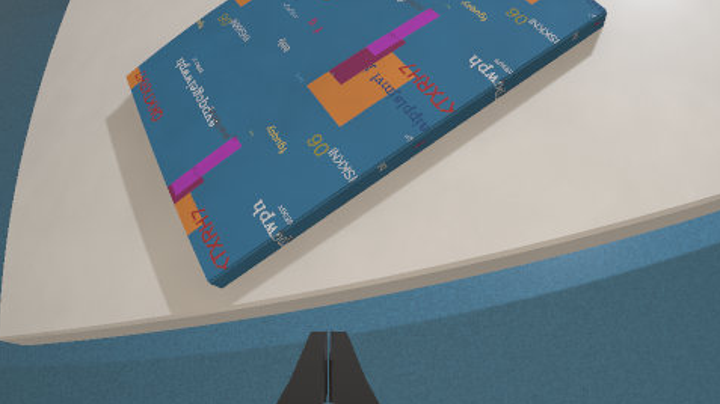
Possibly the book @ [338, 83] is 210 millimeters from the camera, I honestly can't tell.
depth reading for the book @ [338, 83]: 212 millimeters.
